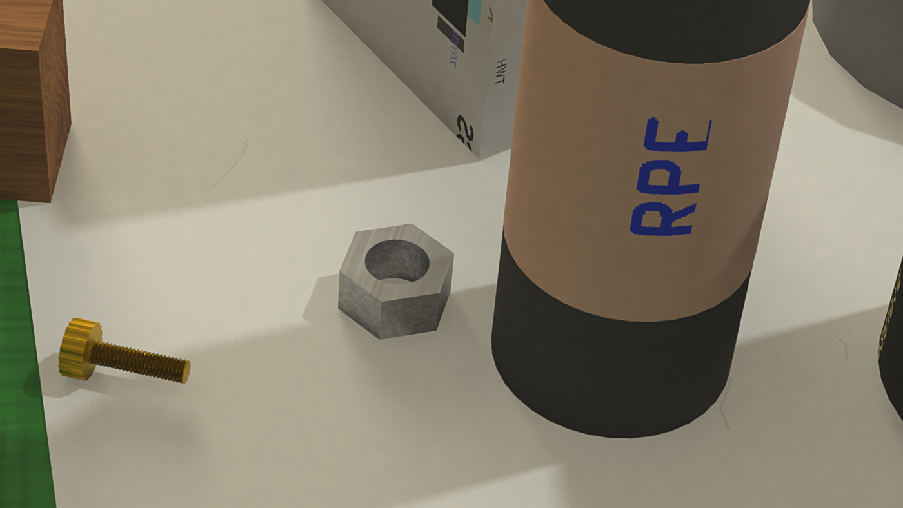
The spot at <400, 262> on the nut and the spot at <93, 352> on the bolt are 83 mm apart.
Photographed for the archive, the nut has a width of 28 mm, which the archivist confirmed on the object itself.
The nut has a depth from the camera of 570 mm.
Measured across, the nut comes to 28 mm.
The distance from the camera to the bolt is 537 mm.
